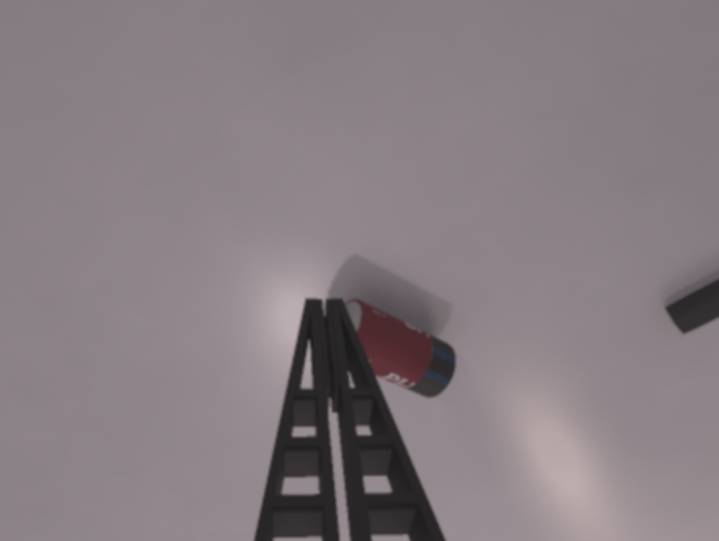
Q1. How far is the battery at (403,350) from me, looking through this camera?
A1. 0.214 m

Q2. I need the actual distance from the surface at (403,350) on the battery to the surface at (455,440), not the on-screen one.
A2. 0.105 m

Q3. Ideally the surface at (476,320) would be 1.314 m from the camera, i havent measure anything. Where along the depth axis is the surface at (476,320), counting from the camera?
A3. 0.241 m

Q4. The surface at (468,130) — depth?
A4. 0.186 m

